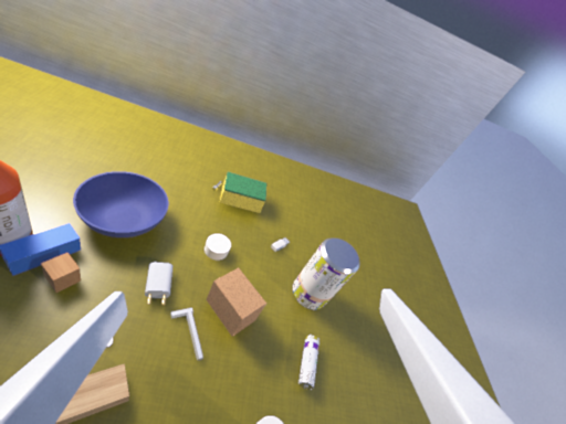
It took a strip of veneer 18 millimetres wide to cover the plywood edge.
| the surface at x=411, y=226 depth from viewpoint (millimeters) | 828 |
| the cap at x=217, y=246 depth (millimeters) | 527 |
